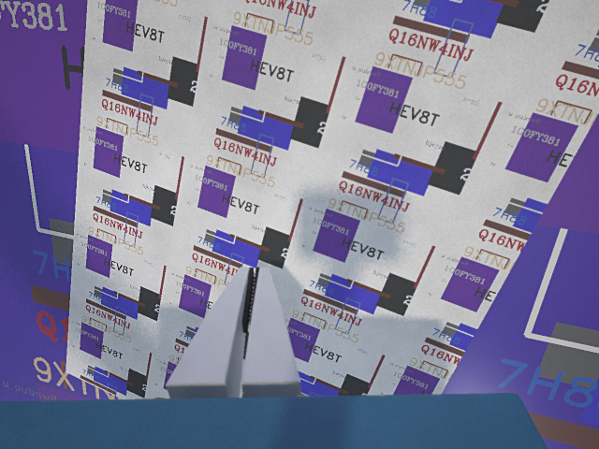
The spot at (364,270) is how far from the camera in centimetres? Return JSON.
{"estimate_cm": 17}

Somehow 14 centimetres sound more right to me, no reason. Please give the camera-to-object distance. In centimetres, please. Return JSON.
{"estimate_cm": 17}

